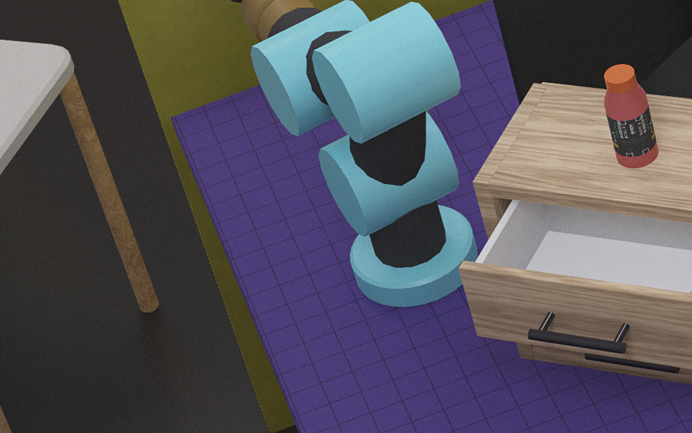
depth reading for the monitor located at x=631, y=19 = 11.3 feet
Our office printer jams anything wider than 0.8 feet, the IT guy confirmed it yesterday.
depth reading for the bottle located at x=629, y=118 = 10.1 feet
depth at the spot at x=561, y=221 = 10.6 feet
